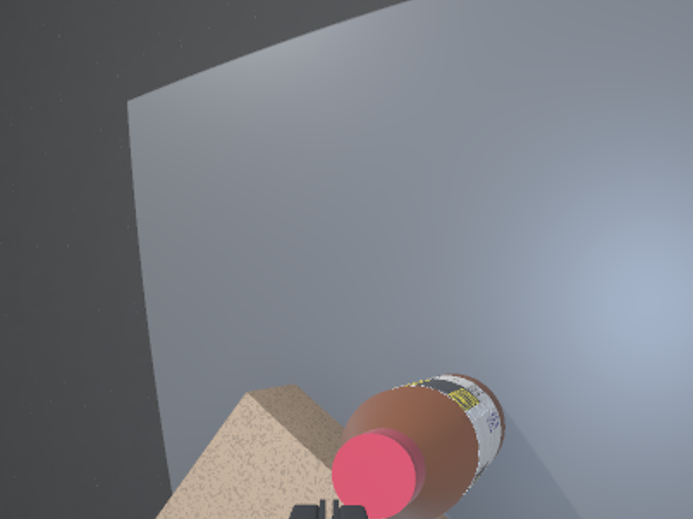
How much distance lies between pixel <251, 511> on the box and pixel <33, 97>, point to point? The direct distance between pixel <251, 511> on the box and pixel <33, 97> works out to 1.797 m.
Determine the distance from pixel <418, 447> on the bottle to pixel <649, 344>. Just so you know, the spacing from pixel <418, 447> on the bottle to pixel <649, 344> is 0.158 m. The distance from pixel <418, 447> on the bottle to pixel <649, 344> is 0.158 m.
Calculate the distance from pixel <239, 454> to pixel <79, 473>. A string stretched from pixel <239, 454> to pixel <79, 473> would measure 1.634 m.
